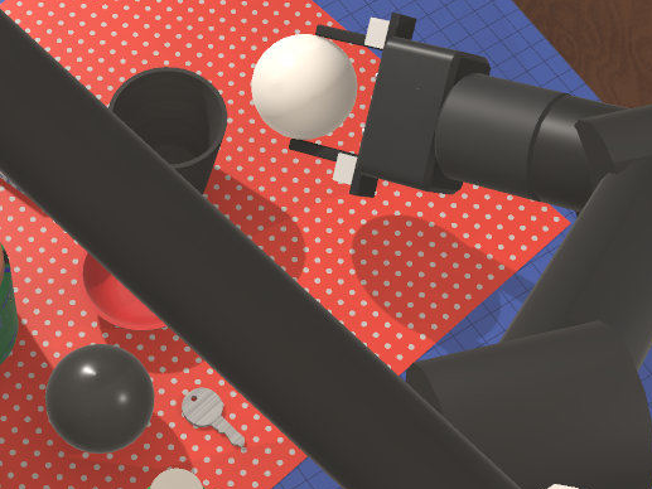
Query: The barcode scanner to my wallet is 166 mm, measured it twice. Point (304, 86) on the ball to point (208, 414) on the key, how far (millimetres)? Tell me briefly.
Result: roughly 213 mm
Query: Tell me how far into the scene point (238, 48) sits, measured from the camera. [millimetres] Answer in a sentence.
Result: I'd say 1364 mm.
